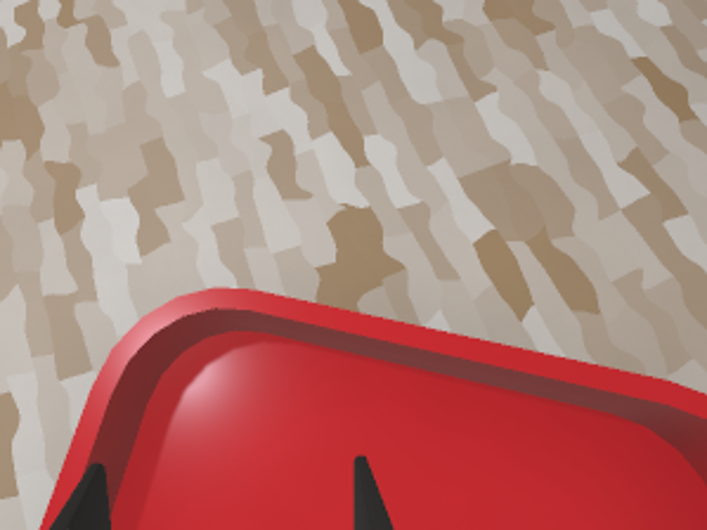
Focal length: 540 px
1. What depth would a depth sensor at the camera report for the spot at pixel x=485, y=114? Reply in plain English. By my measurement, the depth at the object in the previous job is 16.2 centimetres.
Roughly 25.5 centimetres from the viewpoint.
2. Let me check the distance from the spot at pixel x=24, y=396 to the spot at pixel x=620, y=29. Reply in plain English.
The distance is about 31.7 centimetres.
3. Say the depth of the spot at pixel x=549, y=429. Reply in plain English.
Looks like 20.9 centimetres.
